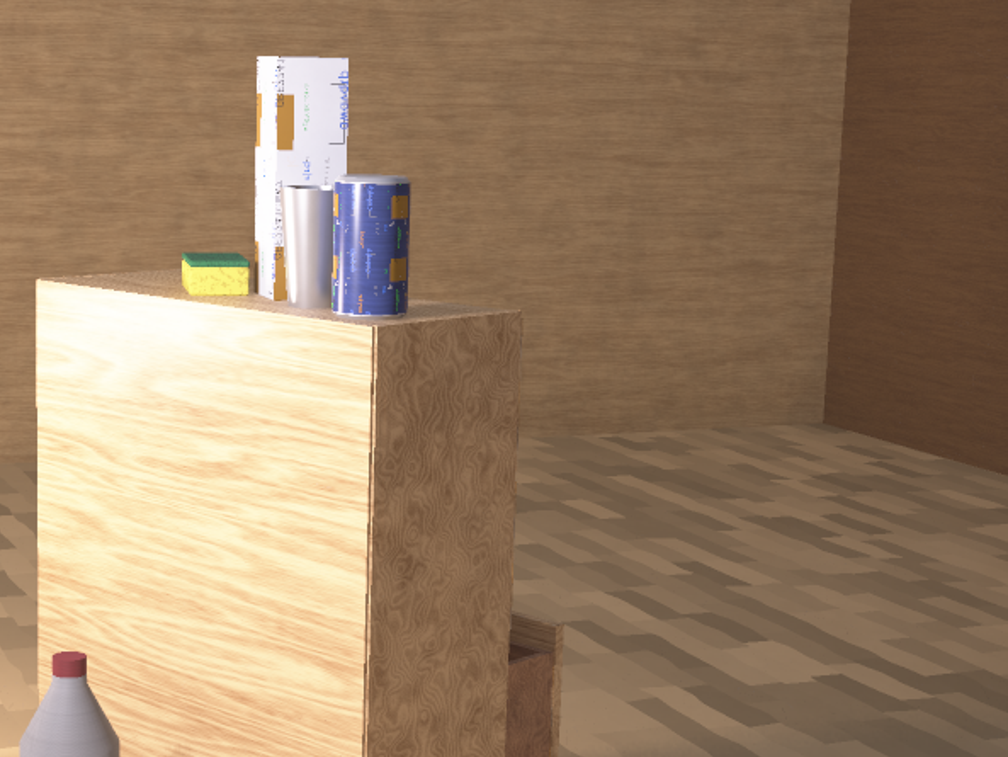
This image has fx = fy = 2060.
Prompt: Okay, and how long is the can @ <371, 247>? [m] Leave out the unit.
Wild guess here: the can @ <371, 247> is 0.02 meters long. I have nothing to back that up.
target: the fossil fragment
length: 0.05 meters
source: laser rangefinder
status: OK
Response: 0.12

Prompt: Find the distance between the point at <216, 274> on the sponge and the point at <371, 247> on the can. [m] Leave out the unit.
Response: 0.23

